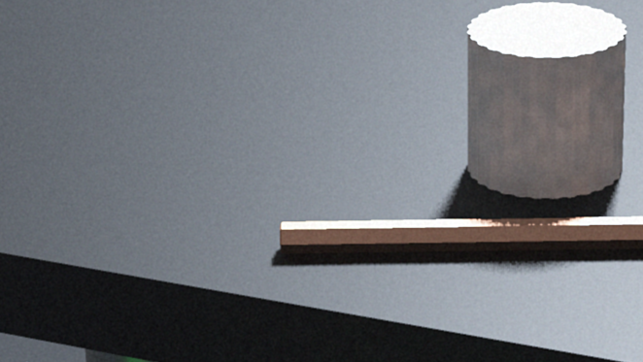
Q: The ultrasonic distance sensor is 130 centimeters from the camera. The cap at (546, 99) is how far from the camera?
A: 40.6 centimeters
